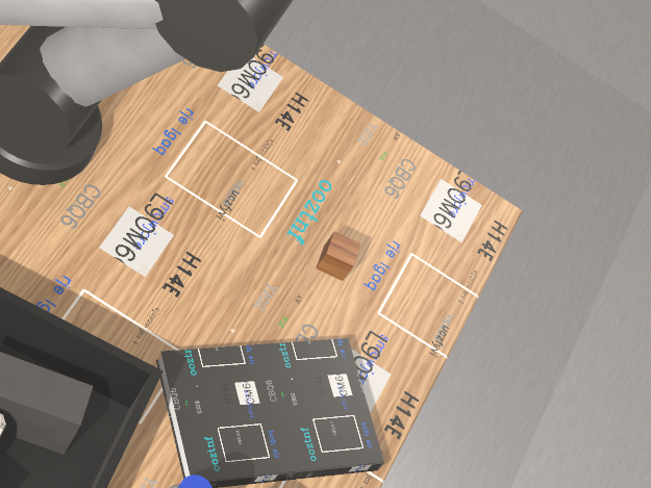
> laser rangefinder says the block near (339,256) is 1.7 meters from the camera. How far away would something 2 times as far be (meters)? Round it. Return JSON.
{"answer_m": 3.4}
